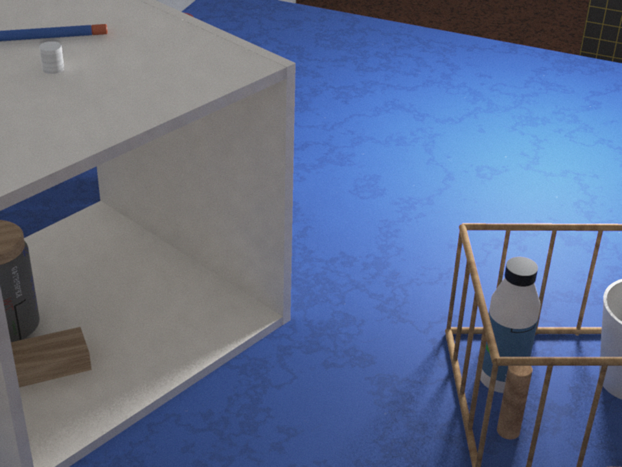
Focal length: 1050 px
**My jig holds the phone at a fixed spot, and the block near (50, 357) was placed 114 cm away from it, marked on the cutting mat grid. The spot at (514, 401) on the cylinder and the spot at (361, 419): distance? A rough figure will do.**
Straight line: 16 cm.

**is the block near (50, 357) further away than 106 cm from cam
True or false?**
true

